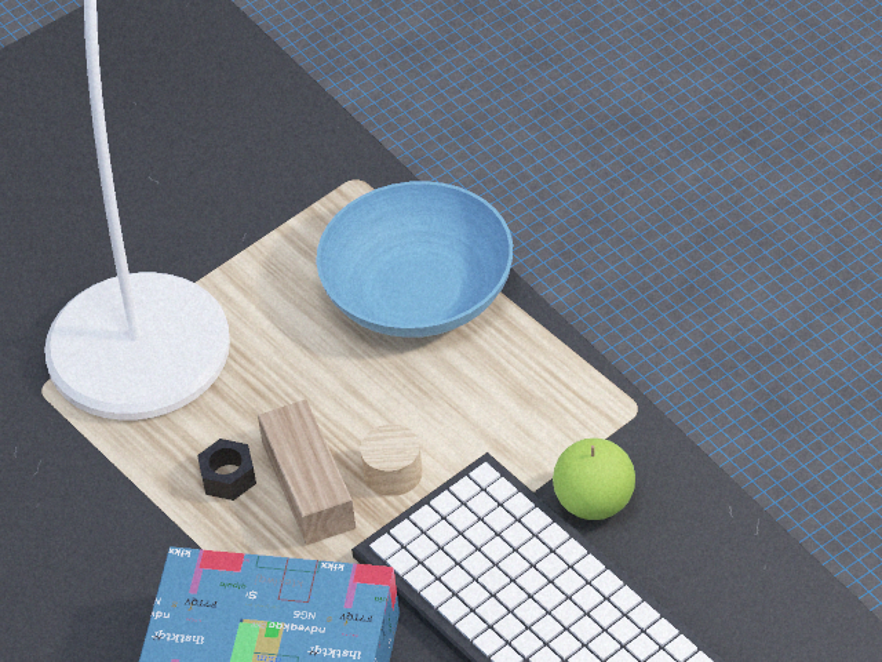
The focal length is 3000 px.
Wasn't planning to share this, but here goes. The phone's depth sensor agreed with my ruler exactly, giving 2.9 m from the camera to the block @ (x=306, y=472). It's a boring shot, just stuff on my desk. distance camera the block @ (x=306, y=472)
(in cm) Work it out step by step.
Depth = 290.0 cm, as given
Answer: 290.0 cm
